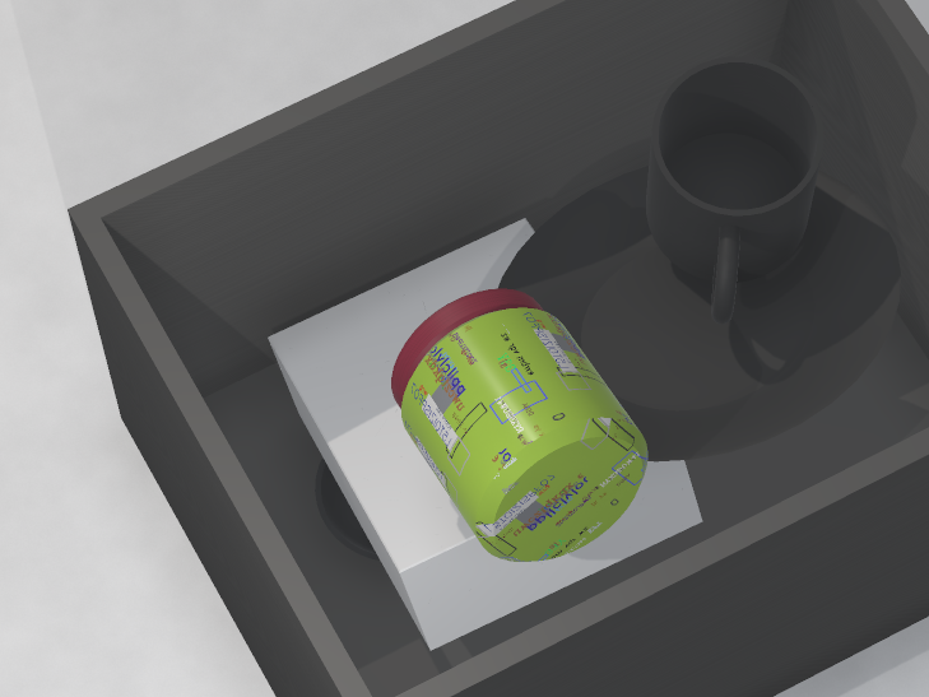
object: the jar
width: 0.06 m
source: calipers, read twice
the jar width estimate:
0.06 m
